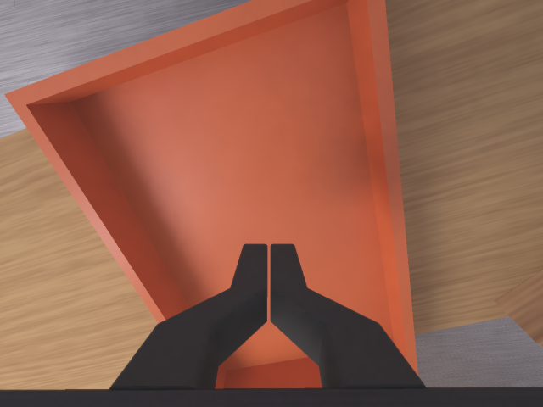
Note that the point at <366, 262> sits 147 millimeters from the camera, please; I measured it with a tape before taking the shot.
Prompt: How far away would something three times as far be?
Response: 441 millimeters.

